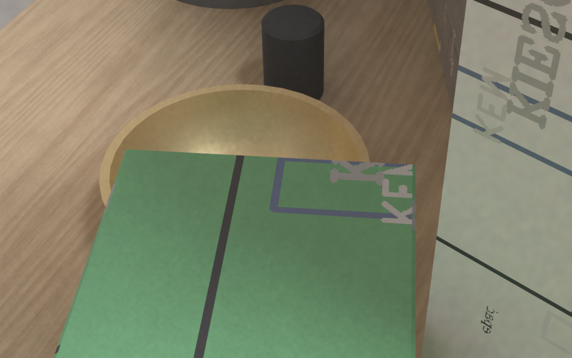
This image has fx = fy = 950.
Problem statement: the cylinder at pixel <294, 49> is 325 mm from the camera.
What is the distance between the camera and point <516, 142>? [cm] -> 13.6 centimetres
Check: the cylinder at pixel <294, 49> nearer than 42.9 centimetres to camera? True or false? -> True
